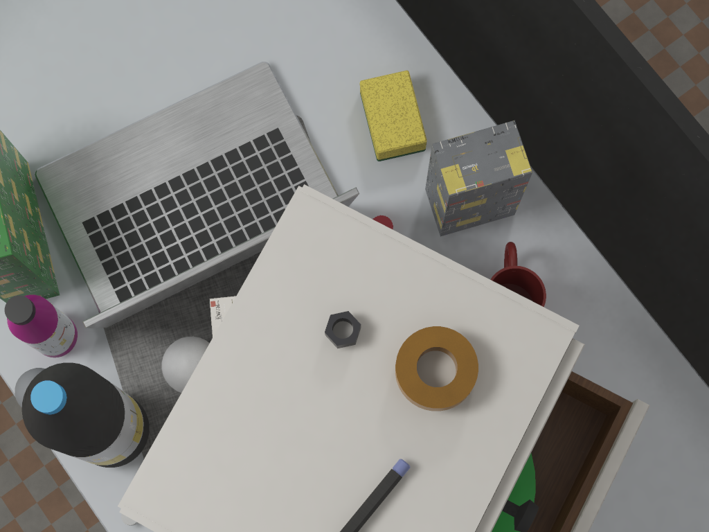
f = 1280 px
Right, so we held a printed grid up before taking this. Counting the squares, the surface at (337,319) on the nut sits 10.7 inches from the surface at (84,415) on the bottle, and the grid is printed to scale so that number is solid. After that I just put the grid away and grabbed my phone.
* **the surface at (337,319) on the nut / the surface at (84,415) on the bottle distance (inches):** 10.7
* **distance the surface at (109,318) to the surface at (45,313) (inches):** 2.9
